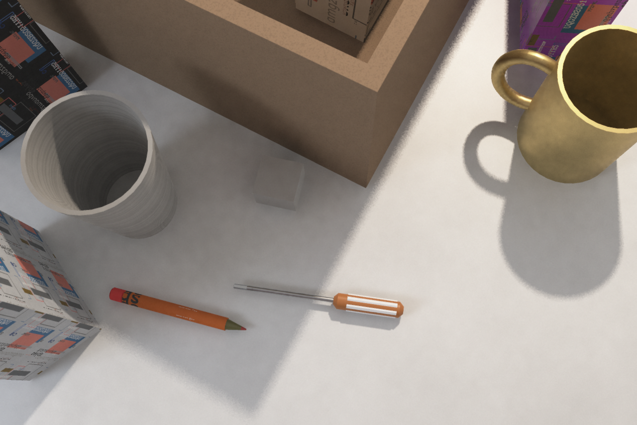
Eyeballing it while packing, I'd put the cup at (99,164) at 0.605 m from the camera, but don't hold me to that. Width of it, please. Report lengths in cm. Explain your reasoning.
Depth ≈ 44.5 cm
Opposite edges: (27, 131), (173, 184)
Size in the image = sqrt((173 - 27)^2 + (184 - 131)^2) = 155 px
Focal length ≈ 660 px
Actual size = depth * size in the image / focal length = 44.5 * 155 / 660 = 10.5 cm
